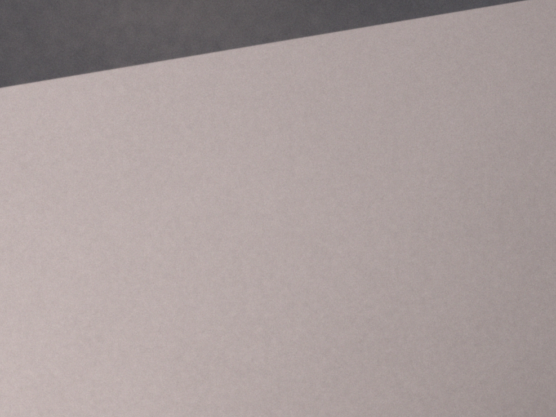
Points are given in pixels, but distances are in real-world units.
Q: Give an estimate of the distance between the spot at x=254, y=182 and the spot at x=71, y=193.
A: 7.5 centimeters
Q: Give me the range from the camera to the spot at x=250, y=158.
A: 53.7 centimeters
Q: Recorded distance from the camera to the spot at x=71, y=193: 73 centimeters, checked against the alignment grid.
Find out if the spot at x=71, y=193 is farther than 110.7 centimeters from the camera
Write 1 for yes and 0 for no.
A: 0
